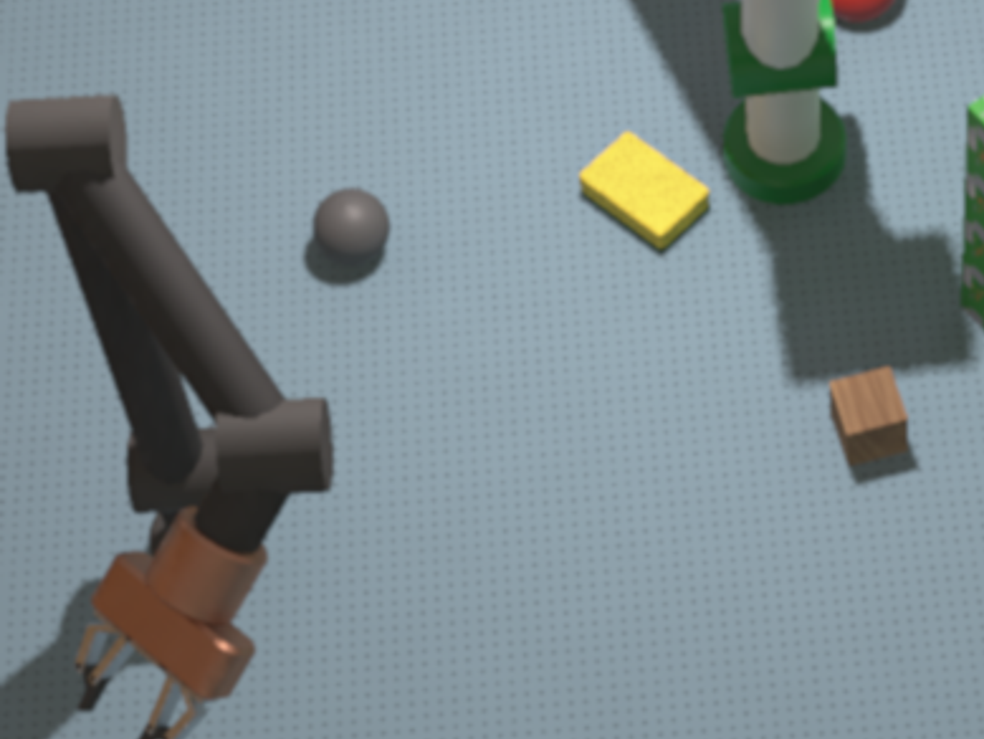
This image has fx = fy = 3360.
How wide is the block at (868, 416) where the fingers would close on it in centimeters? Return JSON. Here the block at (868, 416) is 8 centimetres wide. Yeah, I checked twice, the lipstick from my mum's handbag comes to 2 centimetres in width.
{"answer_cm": 8}
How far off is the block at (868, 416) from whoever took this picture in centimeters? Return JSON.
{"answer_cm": 378}
